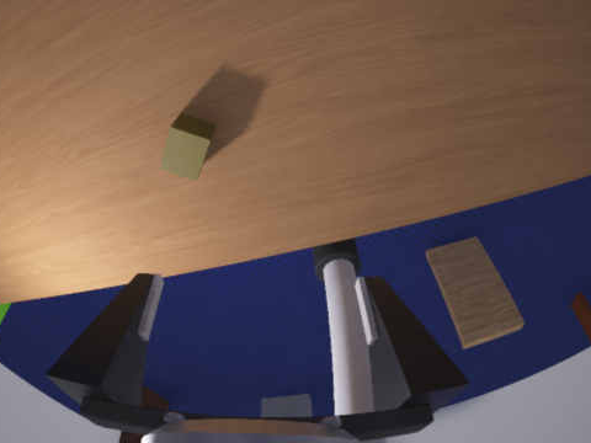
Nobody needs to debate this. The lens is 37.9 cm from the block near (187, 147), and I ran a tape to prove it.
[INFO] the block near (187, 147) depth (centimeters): 37.9
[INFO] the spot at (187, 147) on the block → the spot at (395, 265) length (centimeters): 142.6
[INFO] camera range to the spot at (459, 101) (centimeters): 40.8
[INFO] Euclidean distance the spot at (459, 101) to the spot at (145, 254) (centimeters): 59.6
